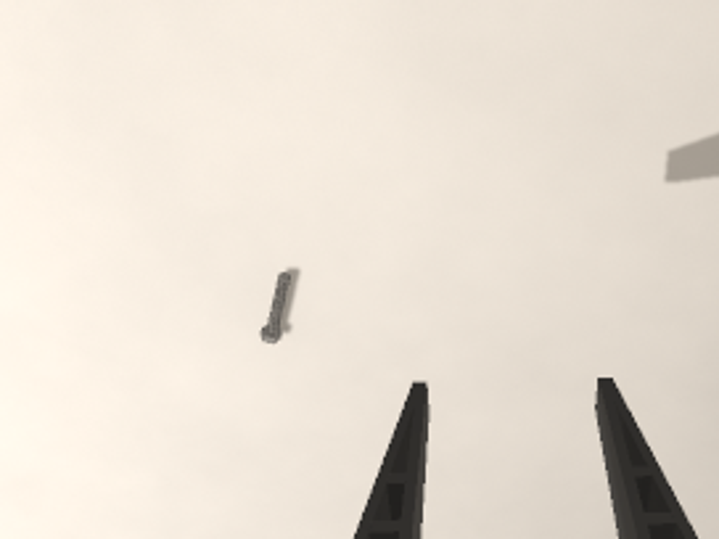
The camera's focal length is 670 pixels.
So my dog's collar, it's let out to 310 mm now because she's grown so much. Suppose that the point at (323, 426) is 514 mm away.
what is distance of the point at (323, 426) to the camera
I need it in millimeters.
514
